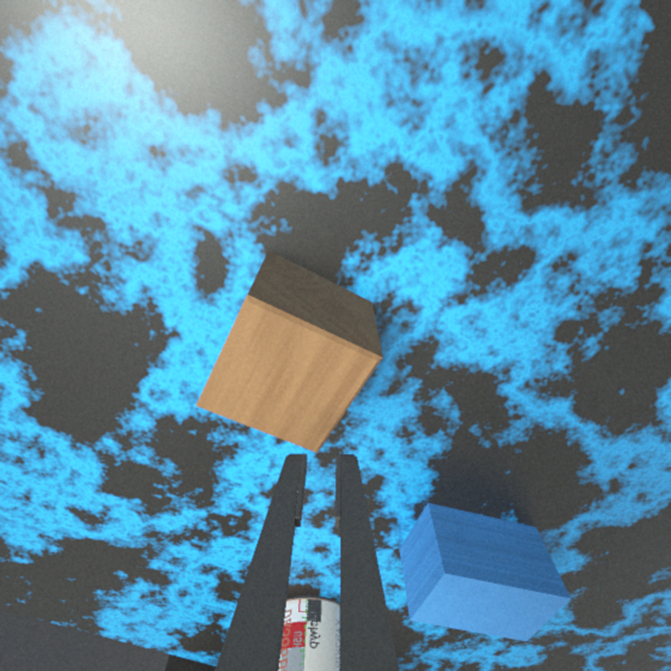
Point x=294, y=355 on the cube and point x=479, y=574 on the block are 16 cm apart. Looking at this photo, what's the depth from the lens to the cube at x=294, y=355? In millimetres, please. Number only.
134

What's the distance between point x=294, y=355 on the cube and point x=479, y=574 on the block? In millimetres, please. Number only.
160

